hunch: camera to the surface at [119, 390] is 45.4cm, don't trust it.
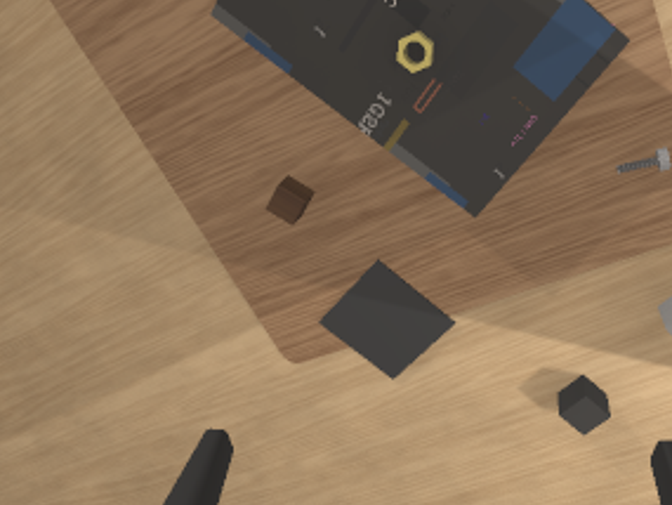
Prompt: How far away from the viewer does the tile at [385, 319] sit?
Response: 48.6cm

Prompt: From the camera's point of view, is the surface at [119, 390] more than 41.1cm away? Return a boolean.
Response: true

